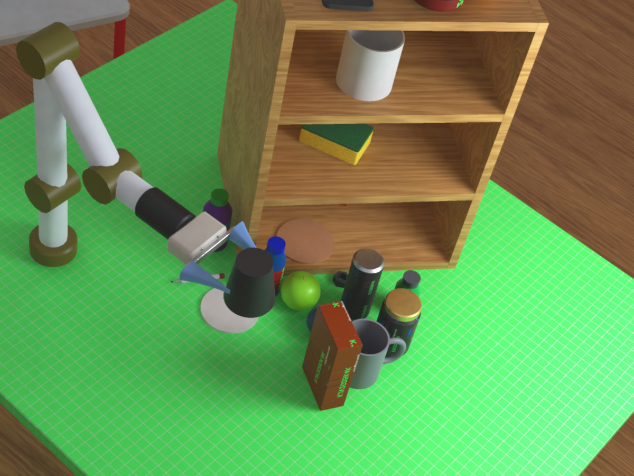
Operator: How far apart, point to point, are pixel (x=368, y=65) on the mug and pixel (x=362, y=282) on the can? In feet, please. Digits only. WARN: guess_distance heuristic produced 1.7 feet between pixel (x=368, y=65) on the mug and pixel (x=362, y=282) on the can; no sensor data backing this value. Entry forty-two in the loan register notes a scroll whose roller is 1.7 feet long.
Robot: 1.2
